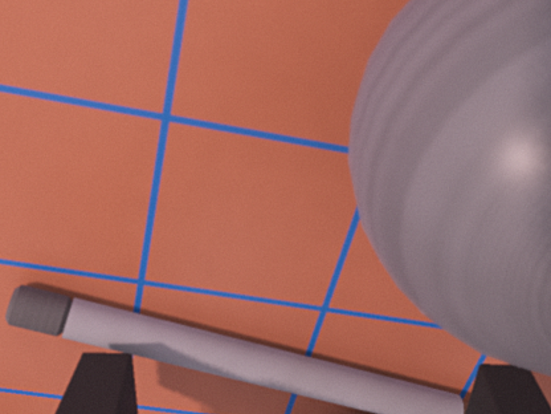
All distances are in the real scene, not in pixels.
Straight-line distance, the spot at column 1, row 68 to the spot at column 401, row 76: 0.069 m.
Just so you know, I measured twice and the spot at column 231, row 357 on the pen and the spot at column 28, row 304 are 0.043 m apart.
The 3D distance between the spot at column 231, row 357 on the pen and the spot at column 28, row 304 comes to 0.043 m.
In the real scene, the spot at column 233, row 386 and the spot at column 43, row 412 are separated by 0.047 m, point to point.
